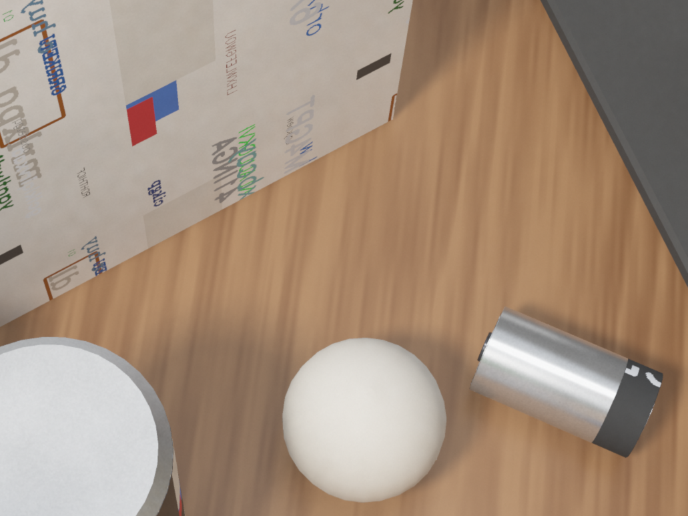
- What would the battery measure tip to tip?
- 0.062 m.
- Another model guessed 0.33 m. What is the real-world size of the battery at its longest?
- 0.062 m.
